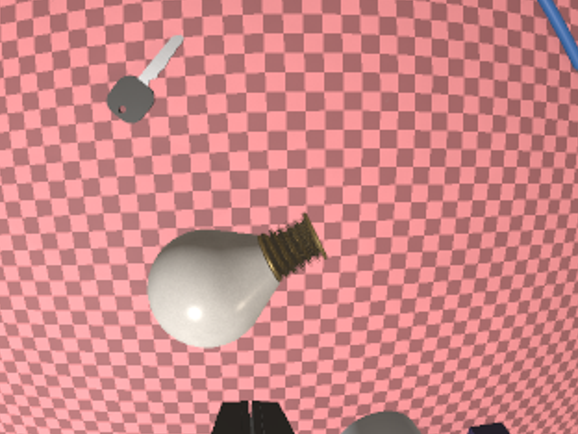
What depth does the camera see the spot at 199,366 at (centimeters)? 26.8 cm
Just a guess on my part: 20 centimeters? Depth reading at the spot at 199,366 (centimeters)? 26.8 cm
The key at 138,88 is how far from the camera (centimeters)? 21.3 cm
